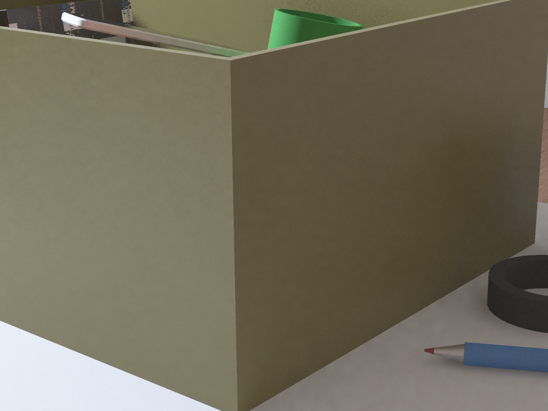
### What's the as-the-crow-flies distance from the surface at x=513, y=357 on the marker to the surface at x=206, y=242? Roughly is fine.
22 cm

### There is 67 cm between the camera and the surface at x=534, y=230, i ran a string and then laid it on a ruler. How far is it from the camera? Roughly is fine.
67 cm

